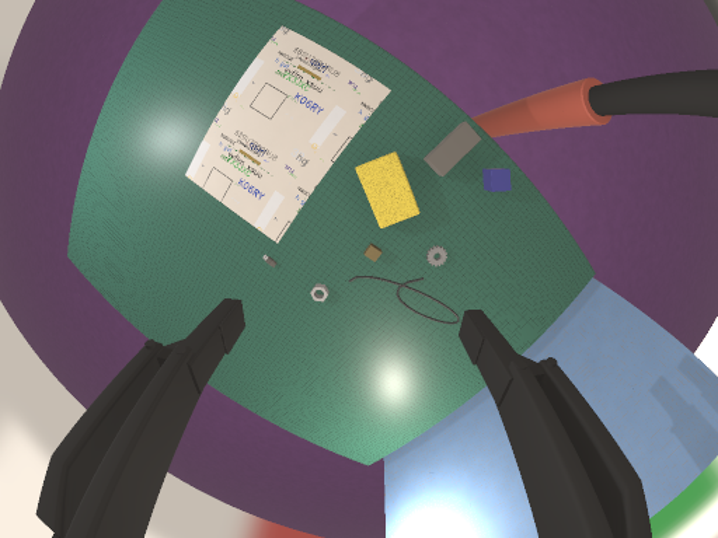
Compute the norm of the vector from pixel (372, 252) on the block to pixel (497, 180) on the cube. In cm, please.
21.9
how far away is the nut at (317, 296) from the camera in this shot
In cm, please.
46.6
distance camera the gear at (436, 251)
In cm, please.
42.9
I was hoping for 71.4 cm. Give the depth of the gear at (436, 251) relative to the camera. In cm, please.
42.9
